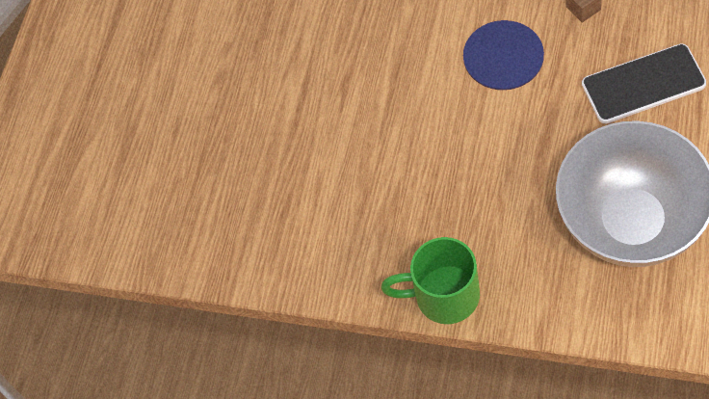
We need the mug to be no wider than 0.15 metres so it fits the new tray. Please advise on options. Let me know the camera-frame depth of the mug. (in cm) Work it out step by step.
Physical size ≈ 8.8 cm
Edges: (412, 261), (479, 299)
Apparent size = sqrt((479 - 412)^2 + (299 - 261)^2) = 77 px
Focal length ≈ 1460 px
Distance = focal length * physical size / apparent size = 1460 * 8.8 / 77 = 166.9 cm
